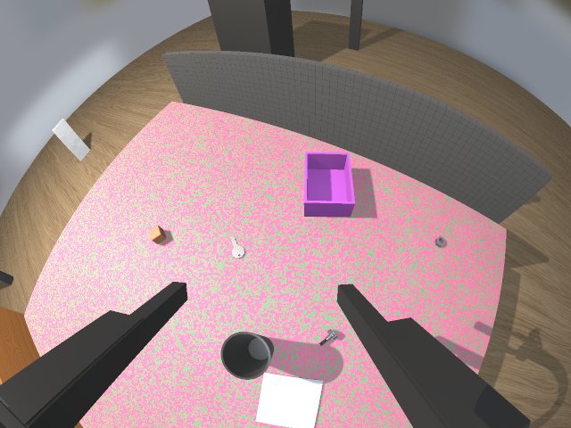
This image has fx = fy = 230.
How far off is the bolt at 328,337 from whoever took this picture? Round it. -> 34 centimeters.
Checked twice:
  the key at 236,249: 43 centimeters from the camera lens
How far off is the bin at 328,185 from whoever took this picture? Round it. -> 48 centimeters.
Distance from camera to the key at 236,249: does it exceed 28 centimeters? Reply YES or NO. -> YES.
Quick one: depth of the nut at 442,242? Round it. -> 40 centimeters.
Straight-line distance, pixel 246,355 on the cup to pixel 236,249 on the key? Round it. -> 20 centimeters.
